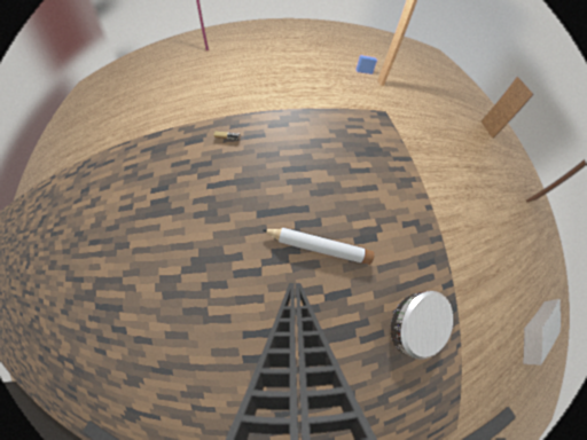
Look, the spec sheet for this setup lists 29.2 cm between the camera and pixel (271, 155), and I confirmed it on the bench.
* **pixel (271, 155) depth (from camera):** 29.2 cm
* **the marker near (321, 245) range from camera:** 23 cm
